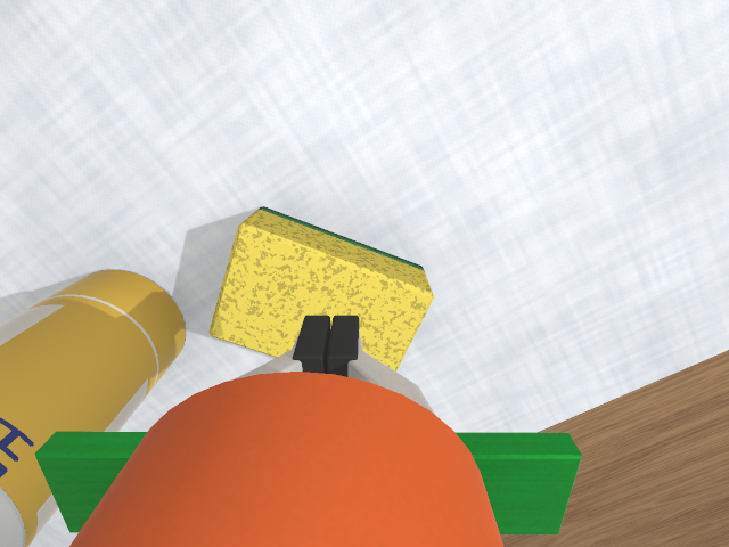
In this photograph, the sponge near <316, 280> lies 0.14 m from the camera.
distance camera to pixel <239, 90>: 0.144 m
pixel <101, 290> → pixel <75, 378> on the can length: 0.045 m
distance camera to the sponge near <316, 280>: 0.14 m
